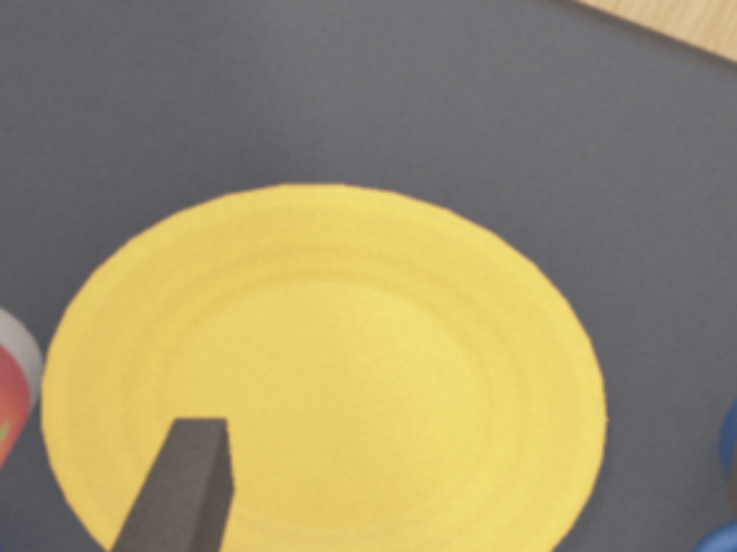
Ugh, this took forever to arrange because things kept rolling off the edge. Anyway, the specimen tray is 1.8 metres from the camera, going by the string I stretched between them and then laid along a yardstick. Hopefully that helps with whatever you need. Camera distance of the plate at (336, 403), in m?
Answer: ~0.333 metres
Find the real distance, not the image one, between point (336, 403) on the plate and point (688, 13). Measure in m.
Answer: ~0.949 metres
